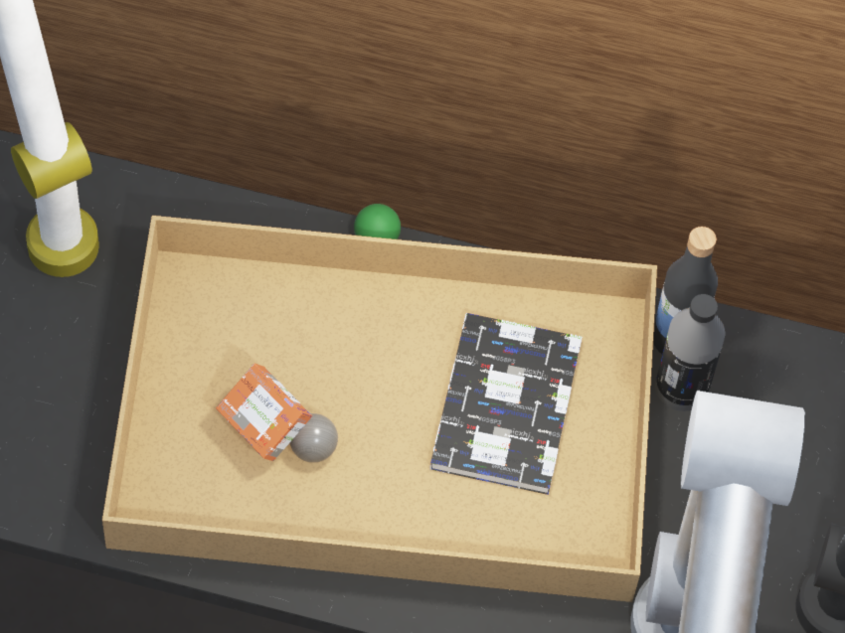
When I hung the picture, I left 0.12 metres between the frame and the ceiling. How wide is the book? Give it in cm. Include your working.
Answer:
Distance from the camera ~ 319.3 cm
Edges: (448, 390), (564, 415)
Size in the image = sqrt((564 - 448)**2 + (415 - 390)**2) = 119 px
Focal length ~ 2740 px
True size = distance from the camera * size in the image / focal length = 319.3 * 119 / 2740 = 13.9 cm
